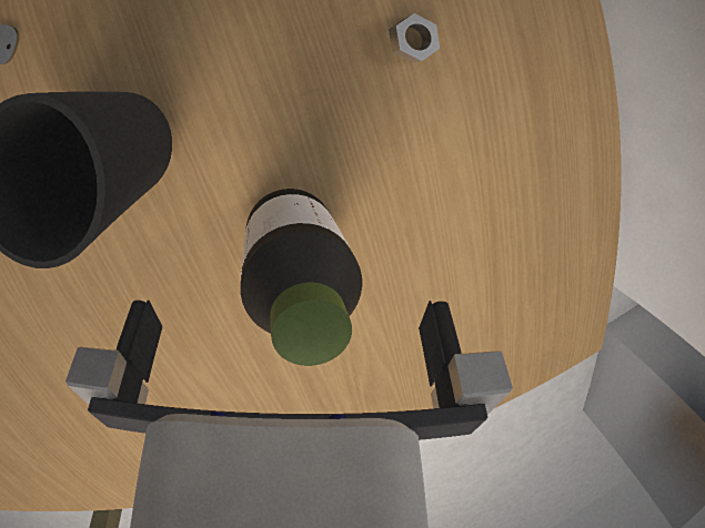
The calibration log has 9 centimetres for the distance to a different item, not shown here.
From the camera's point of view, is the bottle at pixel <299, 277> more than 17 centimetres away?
No
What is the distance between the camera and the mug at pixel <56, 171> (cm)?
15 centimetres
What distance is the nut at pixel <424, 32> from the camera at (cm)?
19.1 centimetres
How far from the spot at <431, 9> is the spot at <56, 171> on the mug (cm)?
24 centimetres
